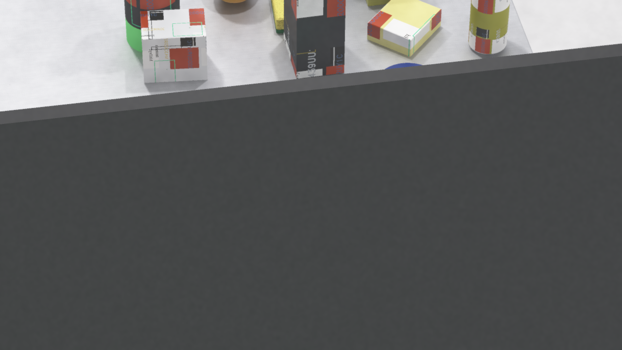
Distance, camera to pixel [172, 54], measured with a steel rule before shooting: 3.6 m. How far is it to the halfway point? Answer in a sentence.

That comes to 1.8 m.

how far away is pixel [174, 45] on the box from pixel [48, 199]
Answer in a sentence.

I get 0.82 m.

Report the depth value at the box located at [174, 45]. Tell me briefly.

3.59 m.

